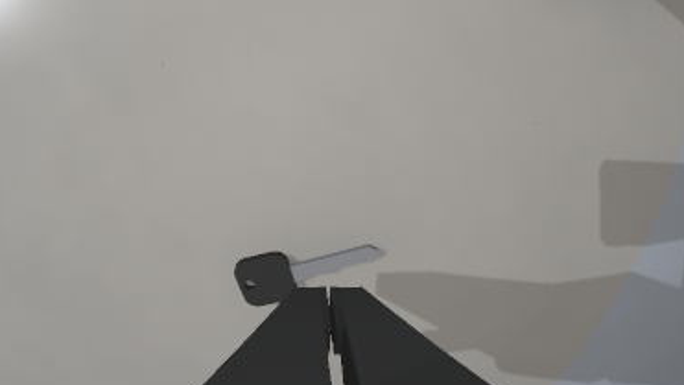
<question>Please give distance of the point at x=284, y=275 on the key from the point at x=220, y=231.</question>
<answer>2.7 cm</answer>
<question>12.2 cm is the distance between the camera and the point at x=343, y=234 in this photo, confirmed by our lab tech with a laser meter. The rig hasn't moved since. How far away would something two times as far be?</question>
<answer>24.4 cm</answer>
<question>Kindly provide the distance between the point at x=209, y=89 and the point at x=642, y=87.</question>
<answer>15.8 cm</answer>
